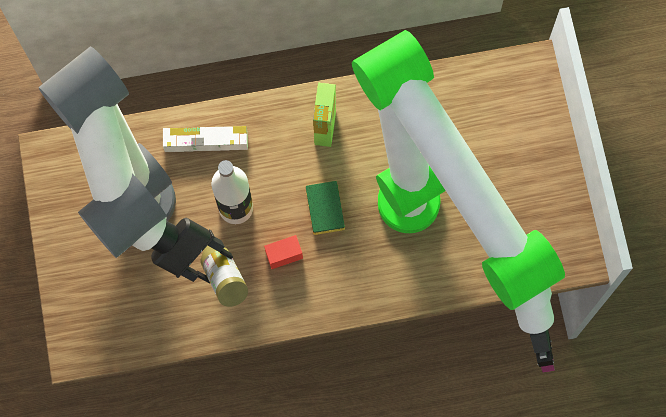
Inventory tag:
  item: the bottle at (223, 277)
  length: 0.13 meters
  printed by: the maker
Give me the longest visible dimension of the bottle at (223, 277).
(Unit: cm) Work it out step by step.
True size = 13.0 cm (from the question)
Answer: 13.0 cm
